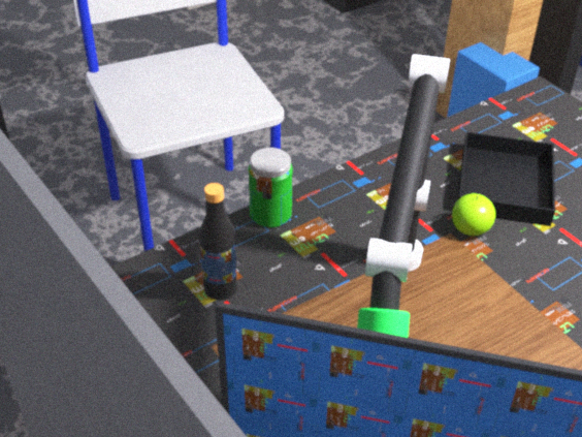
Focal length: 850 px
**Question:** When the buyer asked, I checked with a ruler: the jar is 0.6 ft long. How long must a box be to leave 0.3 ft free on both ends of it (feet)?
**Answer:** 1.2

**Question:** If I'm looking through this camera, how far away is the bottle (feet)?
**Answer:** 5.6

